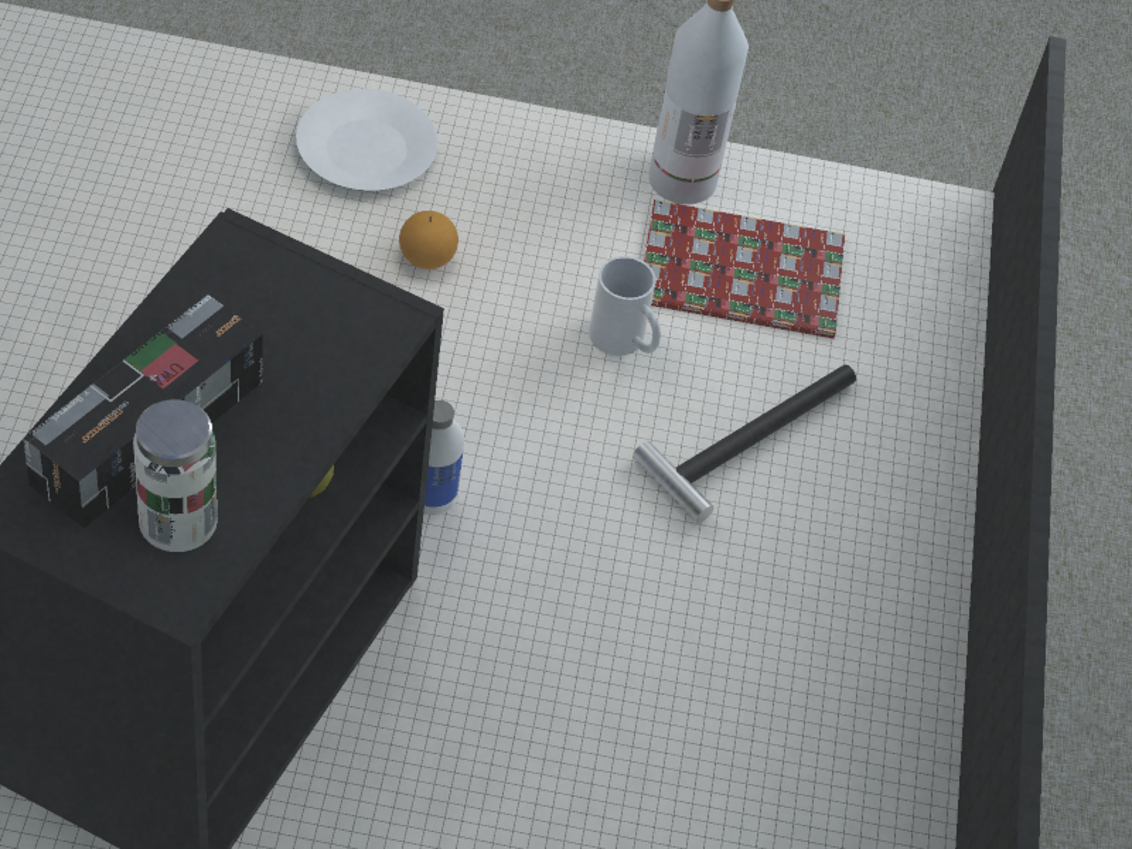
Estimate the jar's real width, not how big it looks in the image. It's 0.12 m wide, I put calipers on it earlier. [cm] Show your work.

Actual size = 12.0 cm (as stated)
Answer: 12.0 cm
